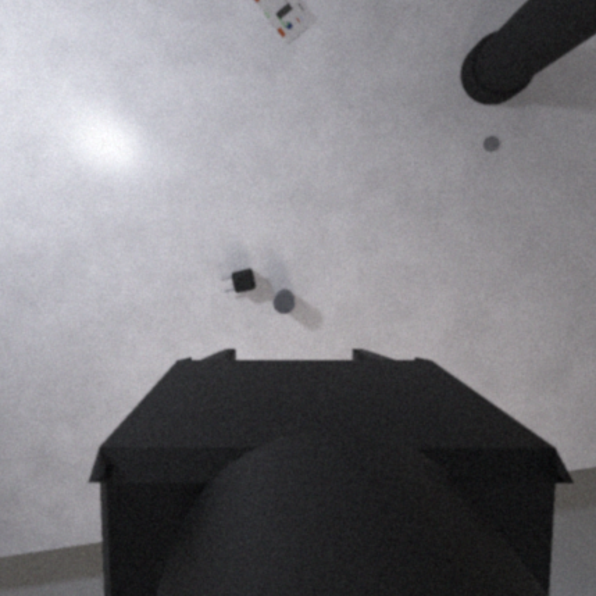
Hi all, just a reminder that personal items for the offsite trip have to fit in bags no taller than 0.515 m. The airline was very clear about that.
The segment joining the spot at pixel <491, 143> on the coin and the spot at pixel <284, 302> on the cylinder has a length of 0.376 m.
